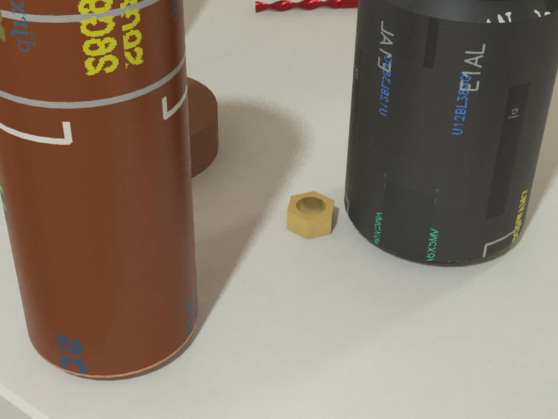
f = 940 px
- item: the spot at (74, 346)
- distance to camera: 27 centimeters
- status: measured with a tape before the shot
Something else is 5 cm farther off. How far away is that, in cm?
32 cm

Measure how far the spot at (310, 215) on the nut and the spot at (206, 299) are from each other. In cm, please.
Roughly 5.1 cm

